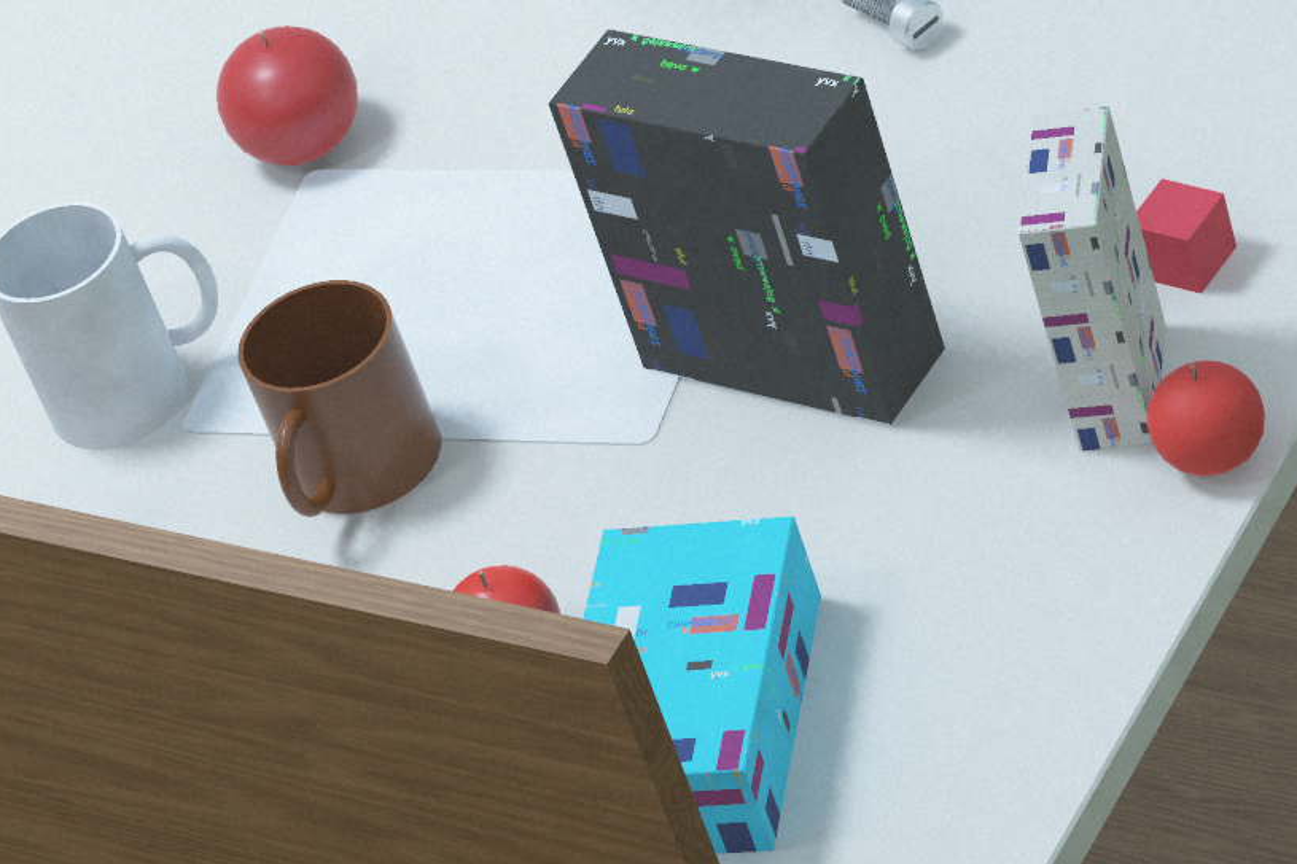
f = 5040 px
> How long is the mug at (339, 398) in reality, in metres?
0.13 meters
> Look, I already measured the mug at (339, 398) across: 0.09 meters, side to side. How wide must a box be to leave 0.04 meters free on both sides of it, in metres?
0.17 meters
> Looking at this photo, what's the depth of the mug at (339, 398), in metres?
2.8 meters
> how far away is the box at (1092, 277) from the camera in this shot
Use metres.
2.65 meters
